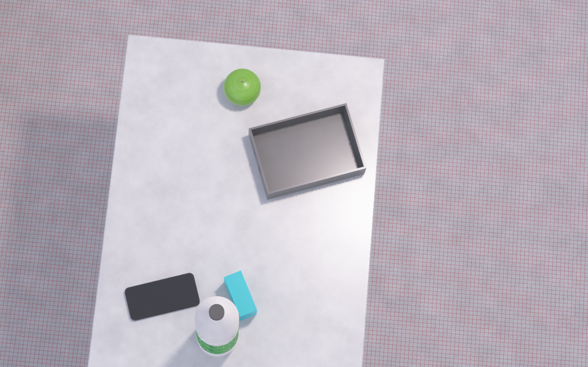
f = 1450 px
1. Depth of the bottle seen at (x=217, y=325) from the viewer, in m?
approximately 2.82 m
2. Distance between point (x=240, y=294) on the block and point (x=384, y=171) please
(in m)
approximately 0.95 m
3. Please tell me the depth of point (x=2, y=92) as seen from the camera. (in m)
approximately 3.9 m
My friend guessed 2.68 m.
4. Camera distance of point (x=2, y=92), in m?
approximately 3.9 m
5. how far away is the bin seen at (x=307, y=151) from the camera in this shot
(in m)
approximately 3.2 m
